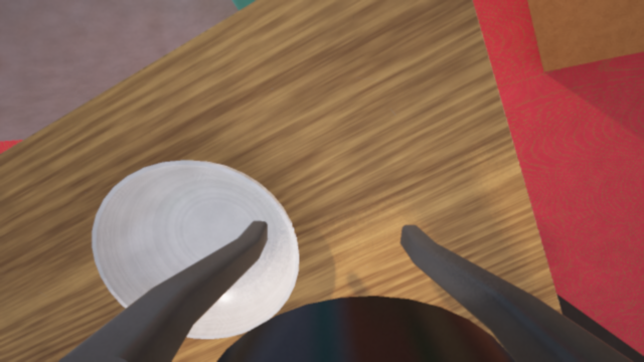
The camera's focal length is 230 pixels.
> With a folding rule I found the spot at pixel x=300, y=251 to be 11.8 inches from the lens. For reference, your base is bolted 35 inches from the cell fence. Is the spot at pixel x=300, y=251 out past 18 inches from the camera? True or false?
false
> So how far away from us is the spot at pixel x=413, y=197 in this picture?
The depth is 11.3 inches.
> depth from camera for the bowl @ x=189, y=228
The depth is 11 inches.
